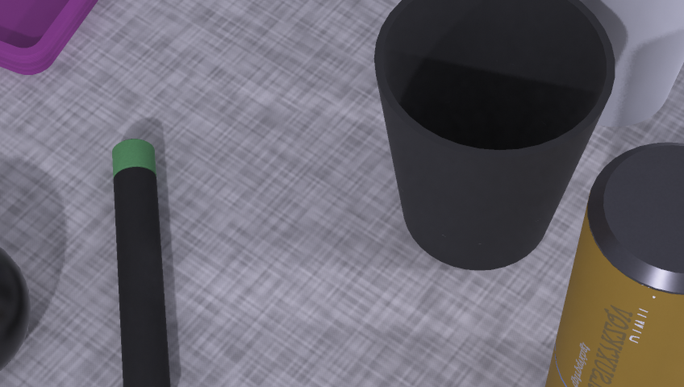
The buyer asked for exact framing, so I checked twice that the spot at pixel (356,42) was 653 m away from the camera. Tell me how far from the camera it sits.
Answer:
About 653 millimeters, going by the photo. Is 653 m a typo?
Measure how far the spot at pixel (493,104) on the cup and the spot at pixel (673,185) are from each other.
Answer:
Approximately 157 millimeters.
